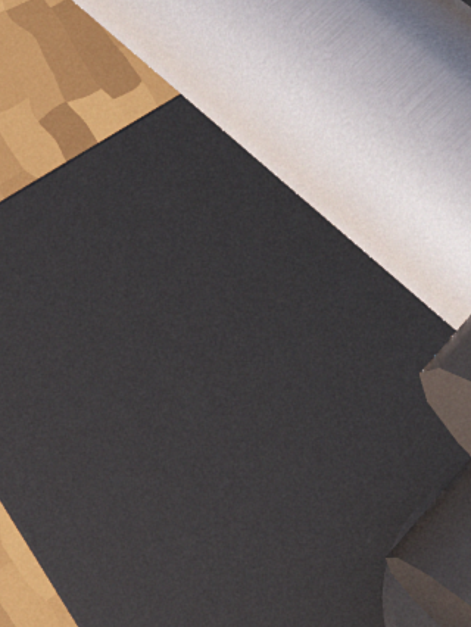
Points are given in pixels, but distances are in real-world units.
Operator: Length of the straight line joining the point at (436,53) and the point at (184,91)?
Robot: Around 8.1 centimetres, point to point.
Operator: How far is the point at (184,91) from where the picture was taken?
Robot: The point at (184,91) sits about 64.9 centimetres away.
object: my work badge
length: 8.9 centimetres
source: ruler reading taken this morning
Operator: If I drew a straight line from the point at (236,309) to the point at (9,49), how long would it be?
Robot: About 73.6 centimetres, straight-line.
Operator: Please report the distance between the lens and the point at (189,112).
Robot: 106.9 centimetres, roughly.
